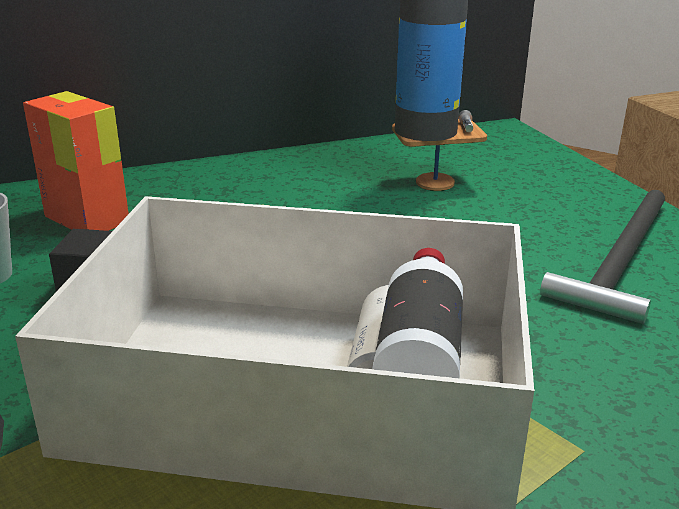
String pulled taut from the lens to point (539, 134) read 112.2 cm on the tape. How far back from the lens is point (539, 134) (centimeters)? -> 112.2
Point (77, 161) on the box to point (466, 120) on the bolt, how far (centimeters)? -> 44.1
